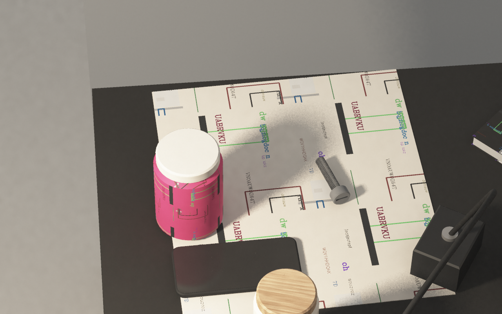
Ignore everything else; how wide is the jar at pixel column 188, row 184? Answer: 8 cm
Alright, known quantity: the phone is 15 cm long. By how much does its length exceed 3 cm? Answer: 12 cm
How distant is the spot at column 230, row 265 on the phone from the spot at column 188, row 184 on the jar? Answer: 12 cm
